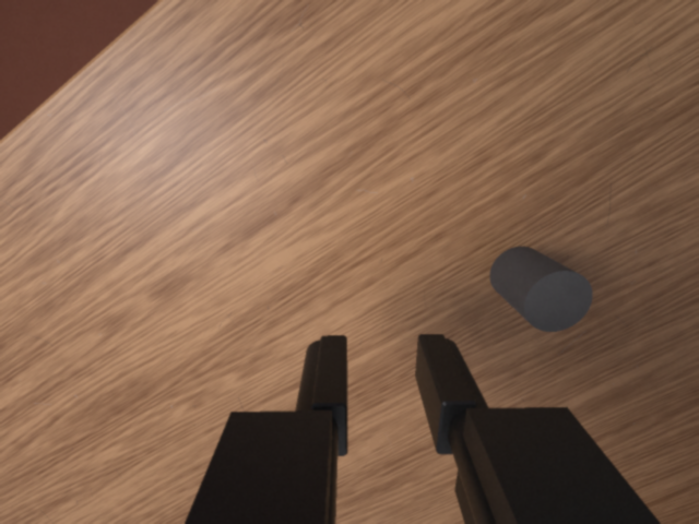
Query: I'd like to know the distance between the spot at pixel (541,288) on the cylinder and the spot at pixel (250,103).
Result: 13.3 centimeters
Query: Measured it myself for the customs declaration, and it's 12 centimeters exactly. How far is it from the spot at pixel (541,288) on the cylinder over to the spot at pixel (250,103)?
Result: 12 centimeters
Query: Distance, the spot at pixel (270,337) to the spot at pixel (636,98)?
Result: 17 centimeters
